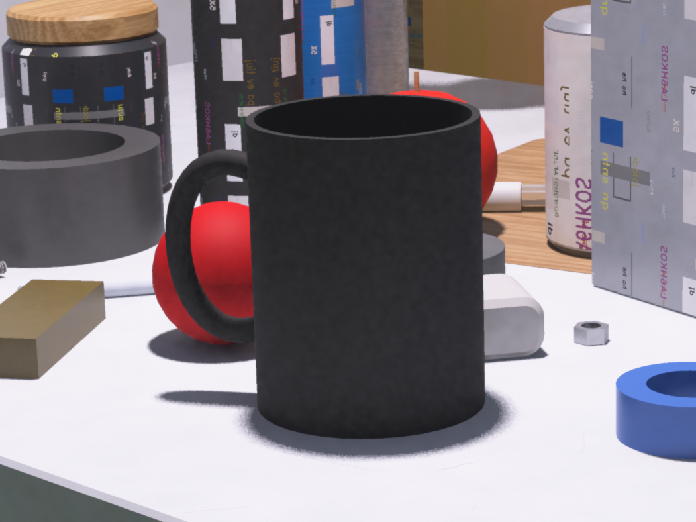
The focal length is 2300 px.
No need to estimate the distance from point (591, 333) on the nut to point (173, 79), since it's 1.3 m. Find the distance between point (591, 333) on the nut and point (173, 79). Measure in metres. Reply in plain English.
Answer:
You said it's 1.3 m.
